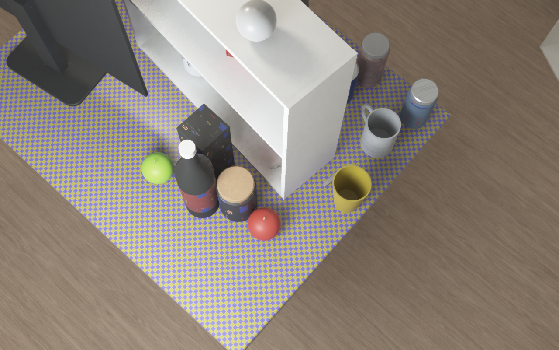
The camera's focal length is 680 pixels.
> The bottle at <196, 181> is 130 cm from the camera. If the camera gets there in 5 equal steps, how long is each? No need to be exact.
26 cm
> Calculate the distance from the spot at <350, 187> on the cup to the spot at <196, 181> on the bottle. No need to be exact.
about 37 cm
